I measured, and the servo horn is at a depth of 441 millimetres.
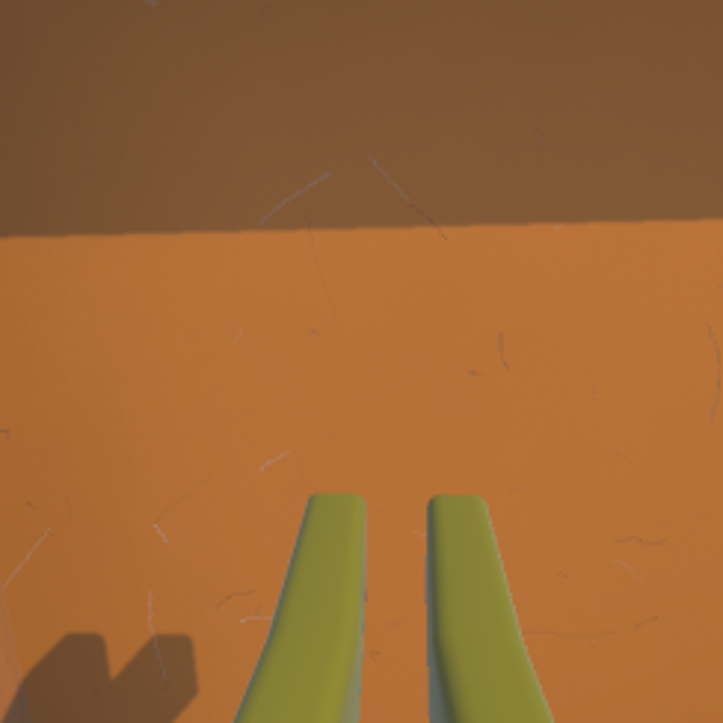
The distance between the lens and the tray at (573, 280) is 151 millimetres.
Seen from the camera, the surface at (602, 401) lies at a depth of 157 millimetres.
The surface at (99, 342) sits 157 millimetres from the camera.
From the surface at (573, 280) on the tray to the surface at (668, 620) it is 51 millimetres.
